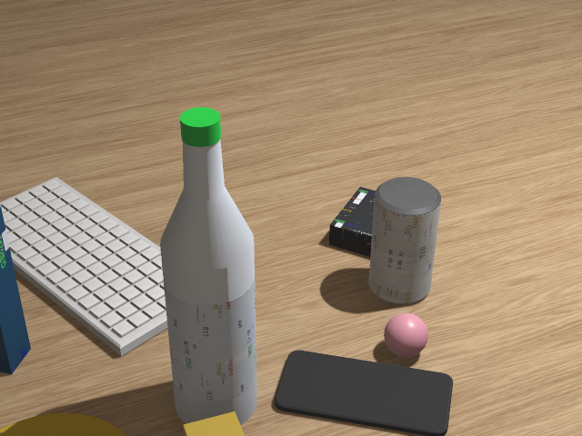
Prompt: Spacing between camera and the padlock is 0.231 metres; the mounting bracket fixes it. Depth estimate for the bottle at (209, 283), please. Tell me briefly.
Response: Close to 0.739 metres.

